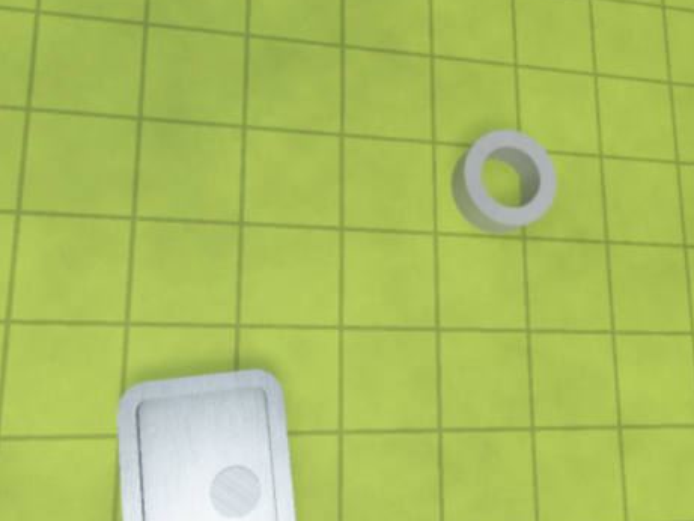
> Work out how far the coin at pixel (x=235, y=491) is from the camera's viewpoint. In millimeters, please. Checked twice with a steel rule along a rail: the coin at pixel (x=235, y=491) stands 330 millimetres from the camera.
330 millimetres.
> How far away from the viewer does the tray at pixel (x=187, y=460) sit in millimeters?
About 331 millimetres.
